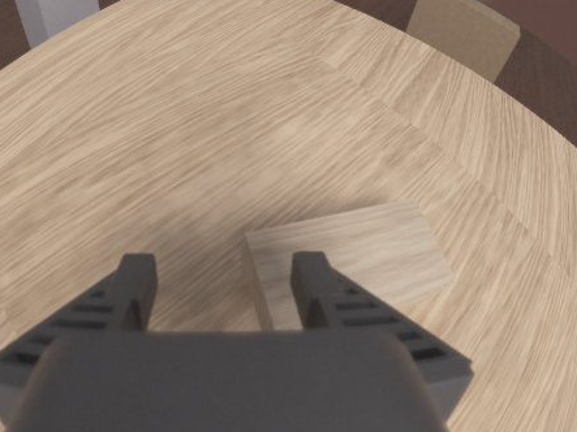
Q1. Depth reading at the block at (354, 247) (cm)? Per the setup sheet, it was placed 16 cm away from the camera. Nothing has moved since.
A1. 16 cm

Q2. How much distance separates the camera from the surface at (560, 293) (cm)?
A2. 20 cm

